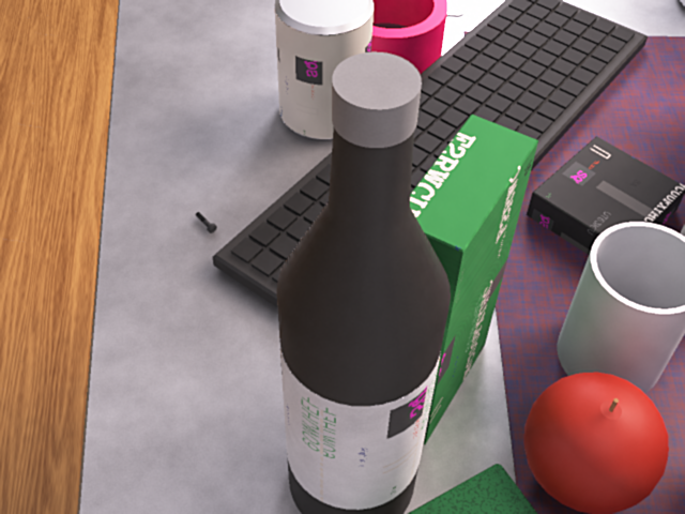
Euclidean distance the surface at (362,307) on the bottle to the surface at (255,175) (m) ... 0.358
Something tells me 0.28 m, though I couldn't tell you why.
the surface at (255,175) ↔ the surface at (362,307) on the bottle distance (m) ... 0.358
